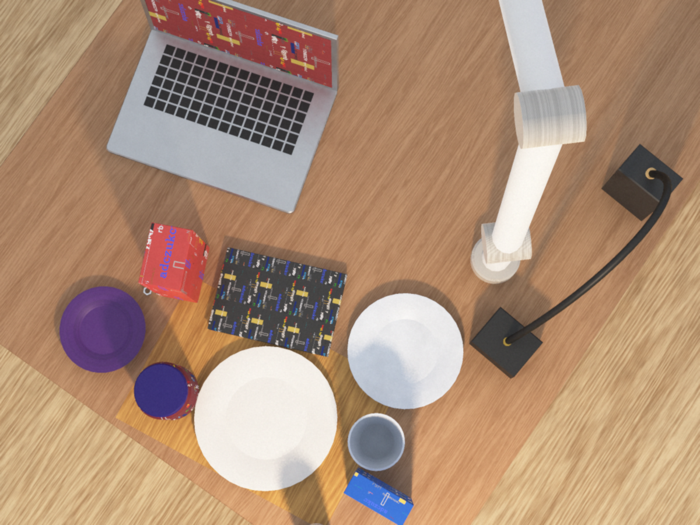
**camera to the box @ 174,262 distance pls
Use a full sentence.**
Relative to the camera, the box @ 174,262 sits at a depth of 1.79 m.

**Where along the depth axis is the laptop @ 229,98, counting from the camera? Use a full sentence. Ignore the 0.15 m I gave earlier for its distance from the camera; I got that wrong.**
Relative to the camera, the laptop @ 229,98 sits at a depth of 1.99 m.

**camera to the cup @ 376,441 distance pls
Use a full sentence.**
The z-distance from the camera to the cup @ 376,441 is 1.91 m.

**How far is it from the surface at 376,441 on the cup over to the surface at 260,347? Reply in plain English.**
Straight-line distance, the surface at 376,441 on the cup to the surface at 260,347: 0.24 m.

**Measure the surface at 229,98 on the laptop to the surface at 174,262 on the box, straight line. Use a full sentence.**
The straight-line distance between the surface at 229,98 on the laptop and the surface at 174,262 on the box is 0.34 m.

